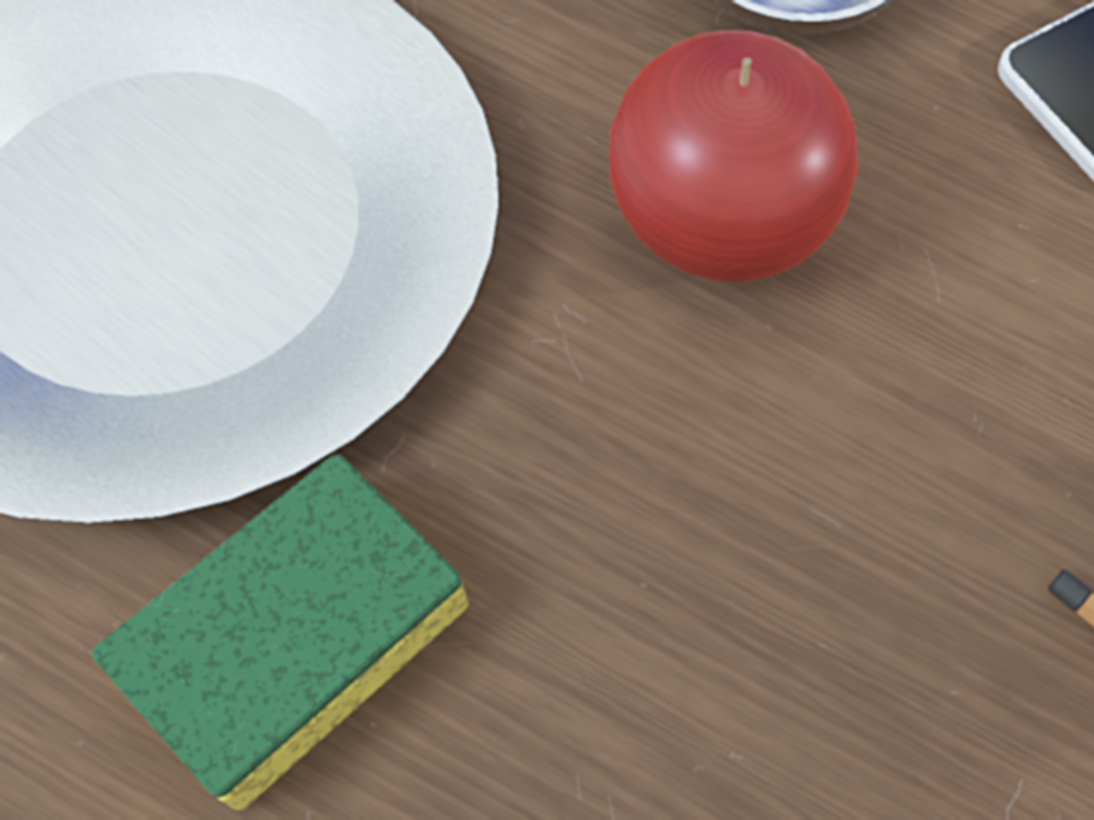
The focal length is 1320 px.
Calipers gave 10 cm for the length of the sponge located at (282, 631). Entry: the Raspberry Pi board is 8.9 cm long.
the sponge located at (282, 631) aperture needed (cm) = 7
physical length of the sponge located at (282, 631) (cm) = 10
